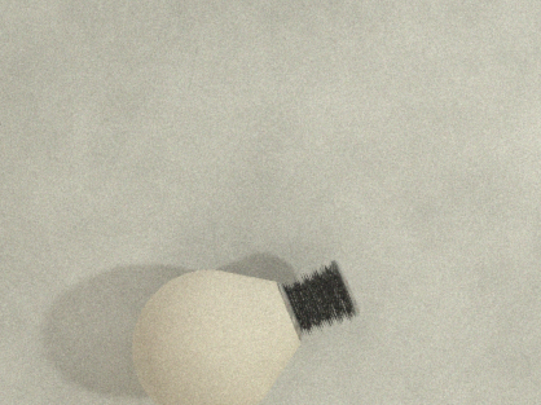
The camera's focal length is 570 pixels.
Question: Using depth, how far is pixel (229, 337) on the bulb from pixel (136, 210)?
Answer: approx 3.1 inches

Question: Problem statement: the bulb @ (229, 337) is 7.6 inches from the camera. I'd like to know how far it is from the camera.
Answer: The answer is 7.6 inches.

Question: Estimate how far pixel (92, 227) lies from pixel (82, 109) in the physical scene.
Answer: It comes to 1.9 inches.

